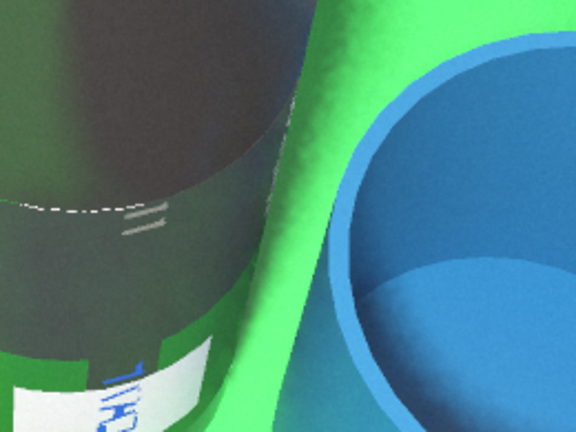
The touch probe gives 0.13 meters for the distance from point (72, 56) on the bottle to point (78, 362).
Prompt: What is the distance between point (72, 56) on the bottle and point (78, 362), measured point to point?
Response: 0.13 meters

